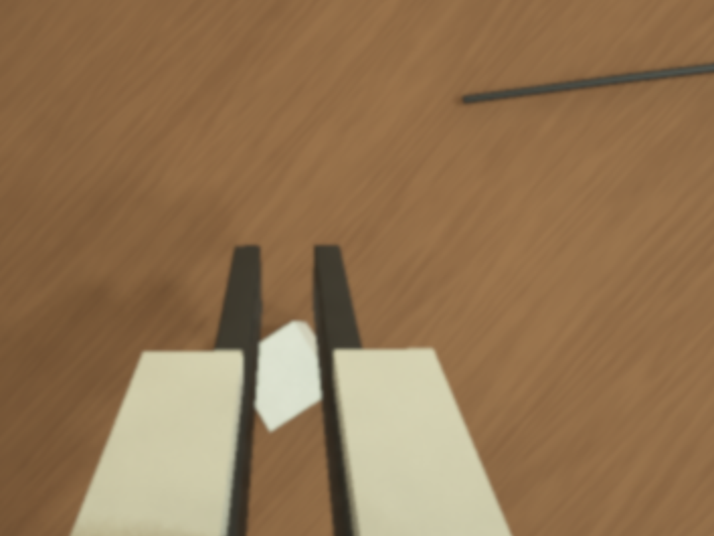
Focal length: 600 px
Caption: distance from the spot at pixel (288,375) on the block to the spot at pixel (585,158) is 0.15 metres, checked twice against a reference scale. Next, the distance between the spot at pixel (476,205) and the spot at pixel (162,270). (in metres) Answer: 0.141 metres
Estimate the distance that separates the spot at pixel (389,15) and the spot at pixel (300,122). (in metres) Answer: 0.064 metres
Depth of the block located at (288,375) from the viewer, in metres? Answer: 0.229 metres
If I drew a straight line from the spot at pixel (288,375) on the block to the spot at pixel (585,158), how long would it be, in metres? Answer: 0.15 metres
